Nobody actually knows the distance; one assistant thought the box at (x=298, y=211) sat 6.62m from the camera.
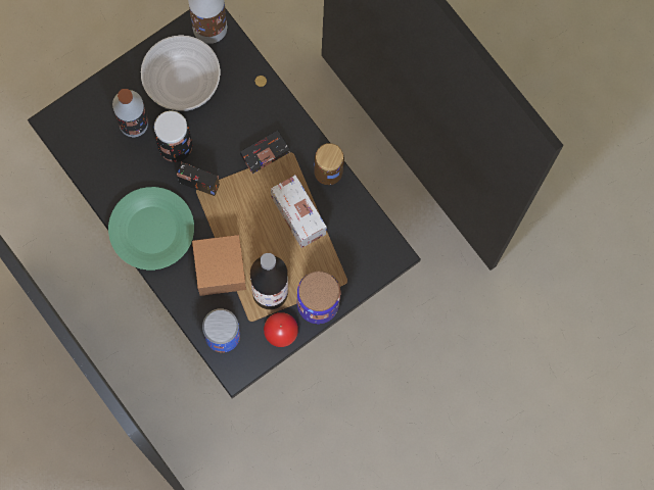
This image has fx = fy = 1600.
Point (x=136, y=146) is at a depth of 3.46m.
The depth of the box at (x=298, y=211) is 3.36m.
